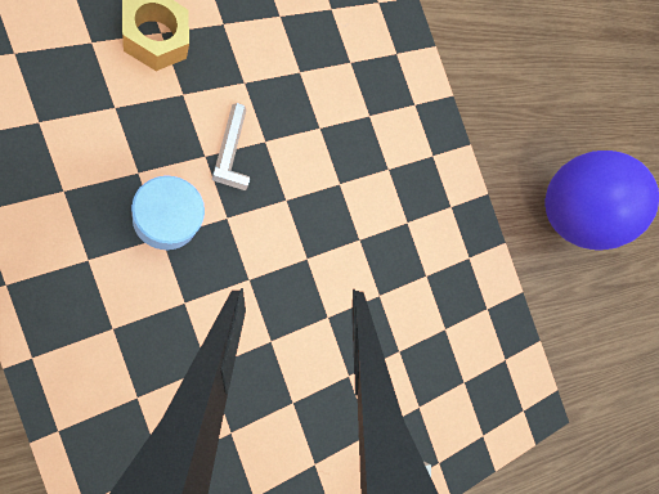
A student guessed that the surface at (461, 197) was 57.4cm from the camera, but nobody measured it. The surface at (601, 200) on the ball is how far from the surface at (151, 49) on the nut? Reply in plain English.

The 3D distance between the surface at (151, 49) on the nut and the surface at (601, 200) on the ball comes to 27.2cm.

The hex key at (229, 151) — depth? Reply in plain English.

The hex key at (229, 151) sits 26.4cm from the camera.

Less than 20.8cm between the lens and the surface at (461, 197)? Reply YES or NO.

NO.

